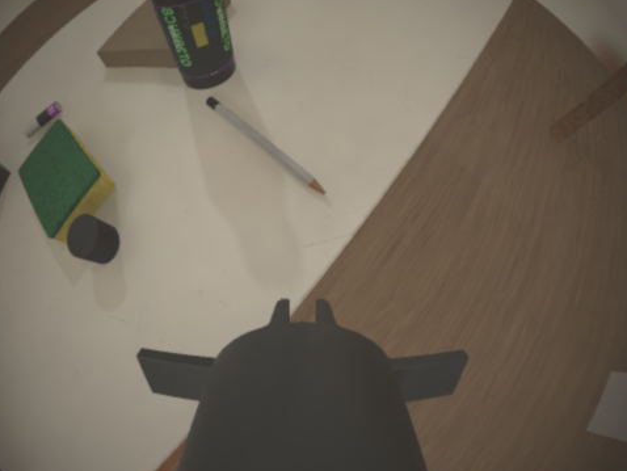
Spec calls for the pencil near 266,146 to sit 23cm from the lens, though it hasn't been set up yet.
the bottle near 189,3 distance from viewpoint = 12cm
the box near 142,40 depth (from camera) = 18cm
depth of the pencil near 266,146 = 18cm
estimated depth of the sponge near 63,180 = 14cm
